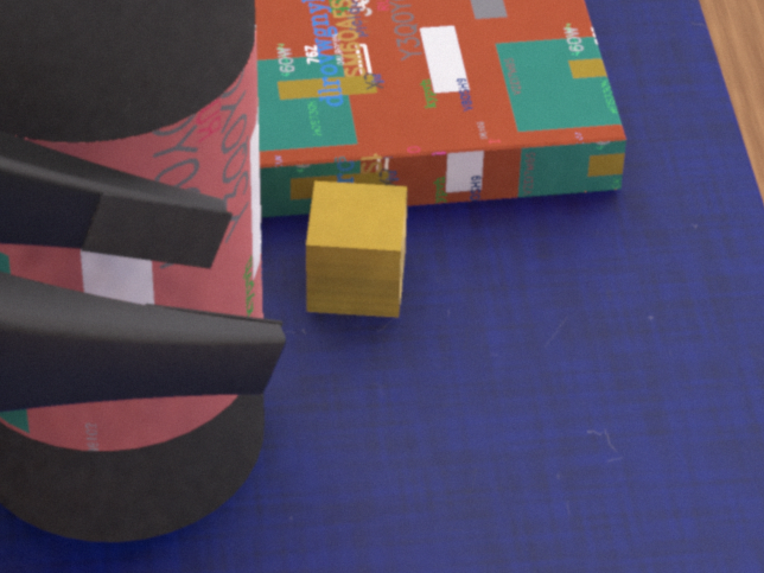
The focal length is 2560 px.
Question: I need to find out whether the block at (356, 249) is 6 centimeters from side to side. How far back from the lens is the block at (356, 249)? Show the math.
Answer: Real size ≈ 3.0 cm
Opposite edges: (306, 245), (403, 252)
Size in the image = √((403 − 306)² + (252 − 245)²) = 97 px
Distance = focal length × real size ÷ size in the image = 2560 × 3.0 ÷ 97 = 79.2 cm
